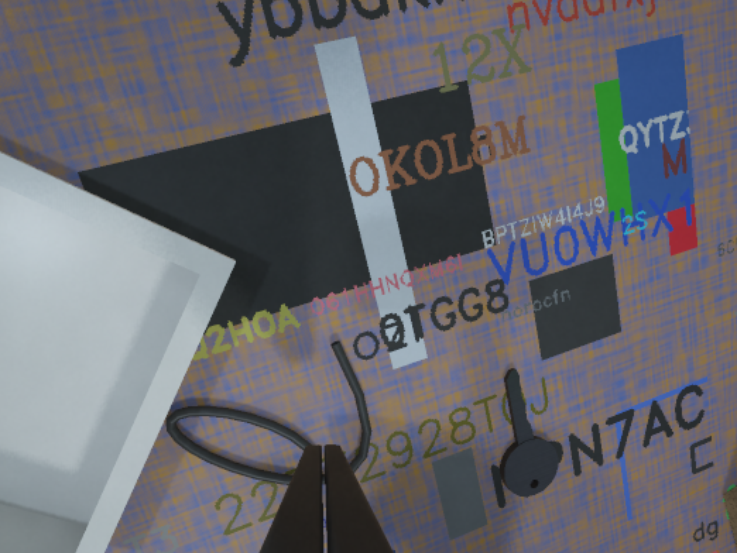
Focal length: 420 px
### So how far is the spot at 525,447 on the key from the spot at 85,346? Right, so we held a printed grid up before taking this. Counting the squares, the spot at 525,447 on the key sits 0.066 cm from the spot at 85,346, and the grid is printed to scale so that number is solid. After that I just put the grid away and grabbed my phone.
Roughly 16.9 cm. The 0.066 cm figure must have the wrong number or unit.

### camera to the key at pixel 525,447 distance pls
~17.3 cm

